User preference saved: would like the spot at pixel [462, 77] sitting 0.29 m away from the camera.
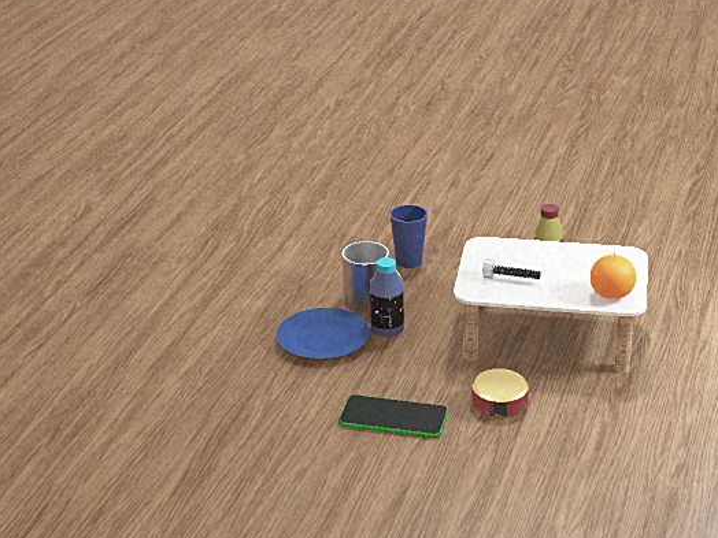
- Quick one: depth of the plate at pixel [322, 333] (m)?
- Looks like 2.37 m.
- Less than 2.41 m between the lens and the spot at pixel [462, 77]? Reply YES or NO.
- NO
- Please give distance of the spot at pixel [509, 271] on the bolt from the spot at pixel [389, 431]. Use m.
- Estimated: 0.33 m.
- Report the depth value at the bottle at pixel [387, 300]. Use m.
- That's 2.33 m.
